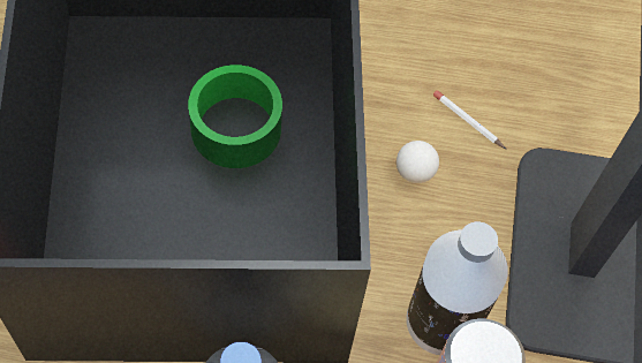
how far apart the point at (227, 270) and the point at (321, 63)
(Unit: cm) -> They're about 40.5 cm apart.
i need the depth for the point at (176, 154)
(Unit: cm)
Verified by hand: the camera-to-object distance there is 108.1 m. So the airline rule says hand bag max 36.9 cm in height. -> I think there's been a mix-up: it looks like 108.1 cm, not 108.1 m.
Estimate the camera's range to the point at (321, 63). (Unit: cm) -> About 114.3 cm from the camera.
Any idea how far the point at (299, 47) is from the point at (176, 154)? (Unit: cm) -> Around 18.4 cm, point to point.
